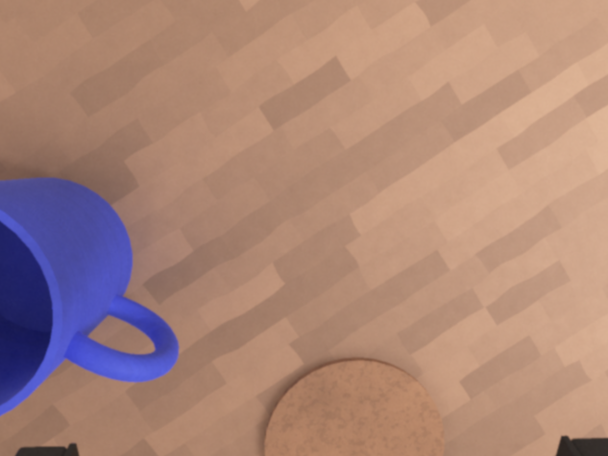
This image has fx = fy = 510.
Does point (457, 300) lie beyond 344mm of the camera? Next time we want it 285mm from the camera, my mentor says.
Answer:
No.
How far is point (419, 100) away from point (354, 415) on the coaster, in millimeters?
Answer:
164
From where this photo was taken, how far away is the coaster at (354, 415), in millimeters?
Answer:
265
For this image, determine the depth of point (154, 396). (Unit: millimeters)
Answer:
259
